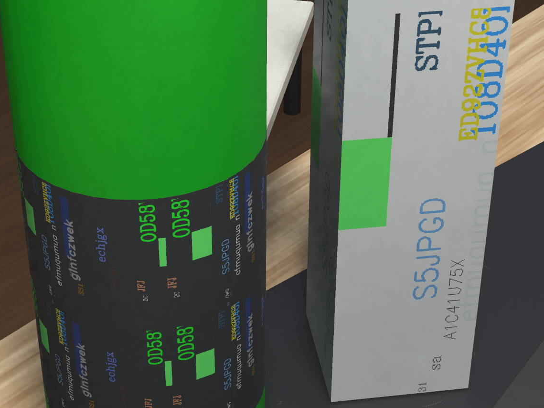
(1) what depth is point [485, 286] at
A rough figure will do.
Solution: Approx. 64 cm.
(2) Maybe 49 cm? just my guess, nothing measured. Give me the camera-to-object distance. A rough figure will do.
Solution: Approx. 64 cm.
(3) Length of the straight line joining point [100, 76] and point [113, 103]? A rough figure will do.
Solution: Approx. 1 cm.
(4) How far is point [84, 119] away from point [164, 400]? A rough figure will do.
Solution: Approx. 12 cm.
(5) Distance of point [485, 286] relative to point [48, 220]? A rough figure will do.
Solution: Approx. 27 cm.
